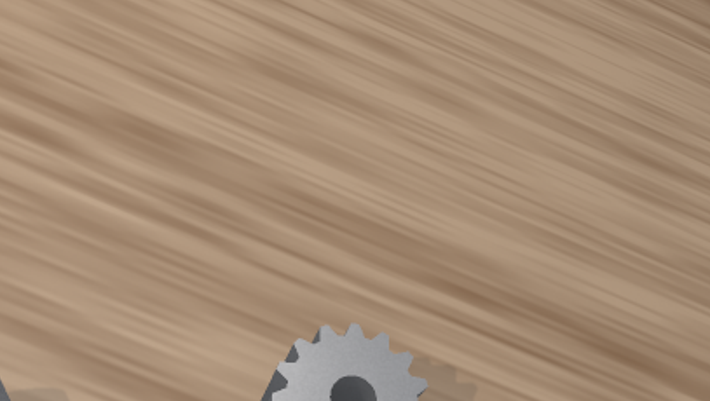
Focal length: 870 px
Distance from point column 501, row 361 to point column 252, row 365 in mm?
75

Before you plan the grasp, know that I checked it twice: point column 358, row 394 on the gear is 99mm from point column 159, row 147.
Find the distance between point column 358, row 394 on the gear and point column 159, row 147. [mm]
99

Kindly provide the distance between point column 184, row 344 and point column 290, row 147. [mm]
76

